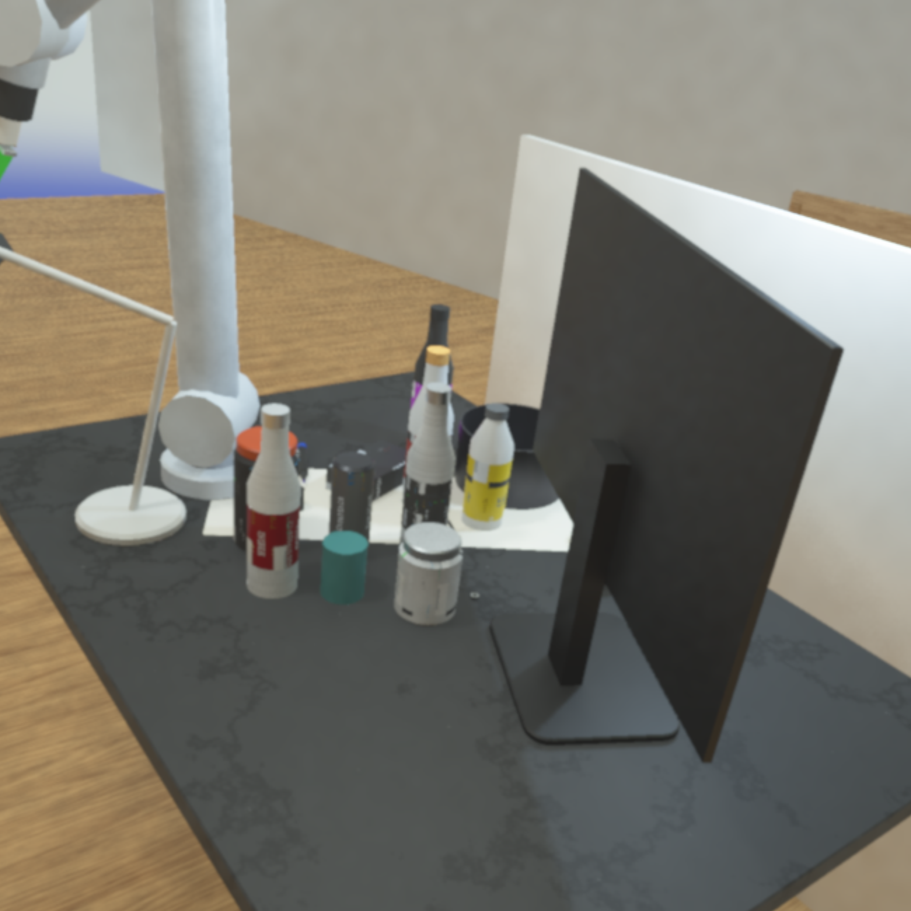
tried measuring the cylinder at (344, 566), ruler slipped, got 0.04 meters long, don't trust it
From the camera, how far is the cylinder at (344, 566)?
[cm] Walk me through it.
Physical size ~ 8.7 cm
Opposite edges: (344, 531), (344, 604)
Apparent size = 604 - 531 = 73 px
Focal length ~ 980 px
Depth = focal length * physical size / apparent size = 980 * 8.7 / 73 = 116.8 cm
